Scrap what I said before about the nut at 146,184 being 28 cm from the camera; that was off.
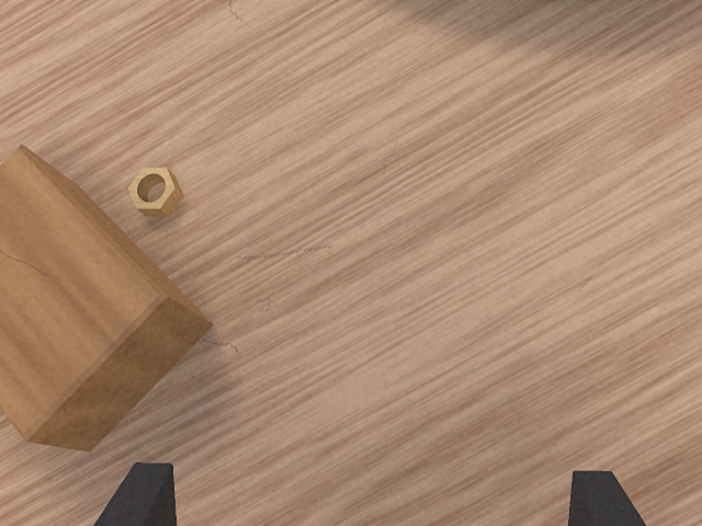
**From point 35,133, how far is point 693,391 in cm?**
20.6

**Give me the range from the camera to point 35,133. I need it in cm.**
26.2

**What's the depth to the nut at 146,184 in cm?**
24.4

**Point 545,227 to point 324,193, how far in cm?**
6.2

